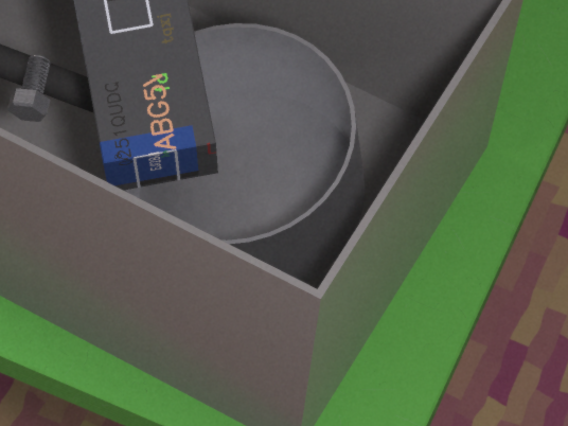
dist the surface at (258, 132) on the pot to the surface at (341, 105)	0.08 meters
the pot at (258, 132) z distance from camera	1.78 meters
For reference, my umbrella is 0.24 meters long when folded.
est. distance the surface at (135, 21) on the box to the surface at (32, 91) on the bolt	0.09 meters
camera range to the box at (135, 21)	1.65 meters
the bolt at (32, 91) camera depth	1.68 meters
